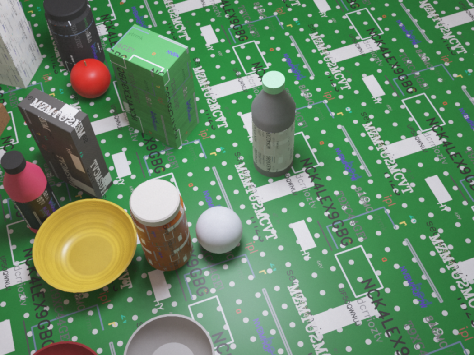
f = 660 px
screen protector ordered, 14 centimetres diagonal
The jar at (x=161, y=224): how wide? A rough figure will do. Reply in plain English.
Around 7 centimetres, I'd say.
